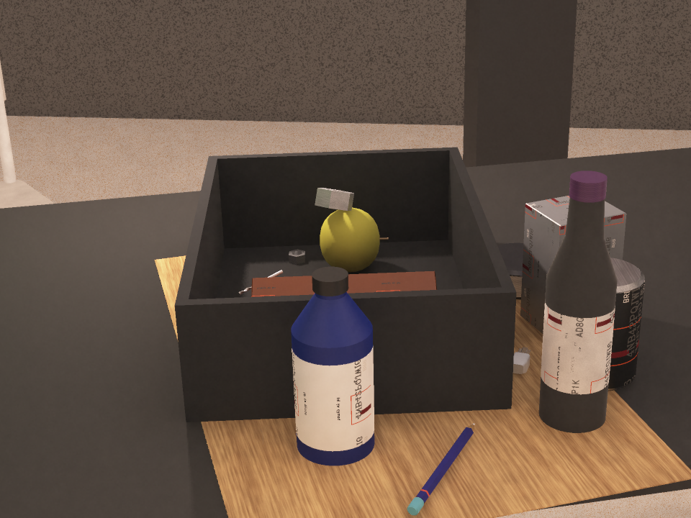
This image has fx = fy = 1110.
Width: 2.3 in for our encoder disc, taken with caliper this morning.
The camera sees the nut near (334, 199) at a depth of 49 in.
